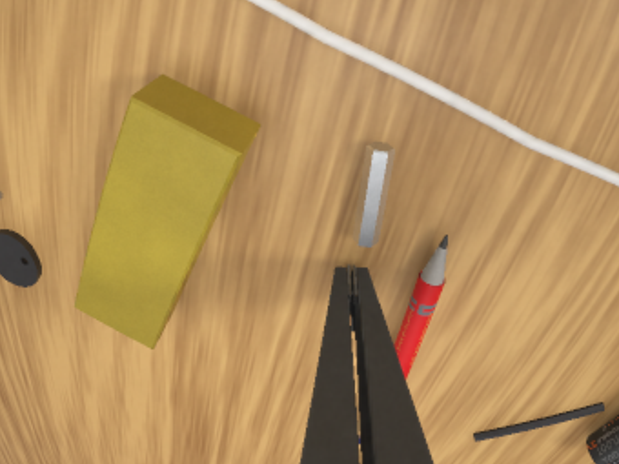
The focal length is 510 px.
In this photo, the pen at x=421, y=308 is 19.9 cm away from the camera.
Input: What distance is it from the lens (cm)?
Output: 19.9 cm
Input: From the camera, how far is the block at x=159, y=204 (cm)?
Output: 17.1 cm
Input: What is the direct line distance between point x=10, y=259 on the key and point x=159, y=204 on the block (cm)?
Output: 12.3 cm
